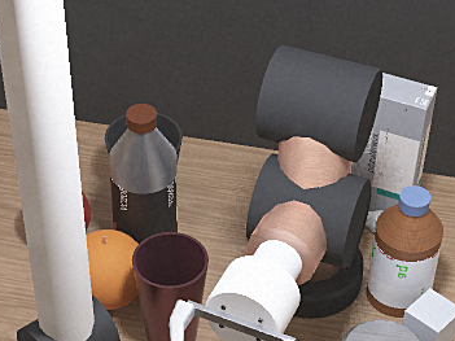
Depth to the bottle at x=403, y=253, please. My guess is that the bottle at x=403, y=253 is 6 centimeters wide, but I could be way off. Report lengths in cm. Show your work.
Physical span ≈ 6.5 cm
Edges: (372, 246), (437, 256)
Apparent span = √((437 − 372)² + (256 − 246)²) = 66 px
Focal length ≈ 1320 px
Distance = focal length × physical span / apparent span = 1320 × 6.5 / 66 = 130.0 cm
